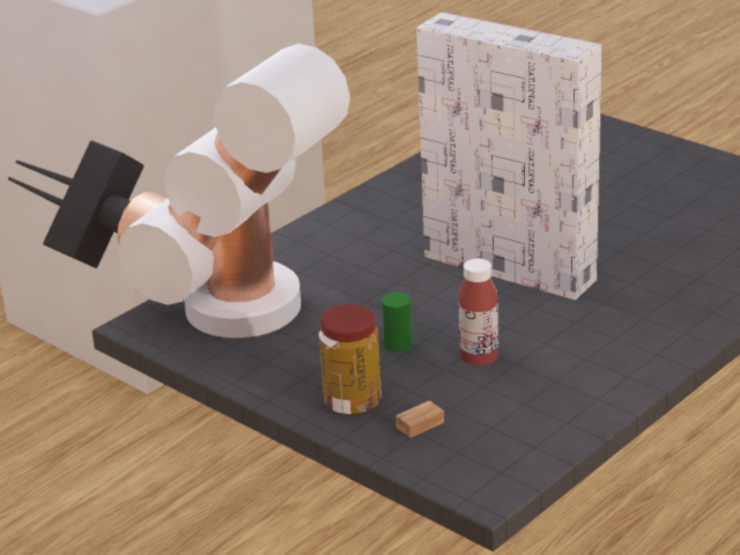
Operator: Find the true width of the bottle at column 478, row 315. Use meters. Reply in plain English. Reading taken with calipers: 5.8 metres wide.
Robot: 5.8 metres can't be right. It looks like about 0.04 metres.
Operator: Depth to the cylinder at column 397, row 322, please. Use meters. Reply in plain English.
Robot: About 2 metres.
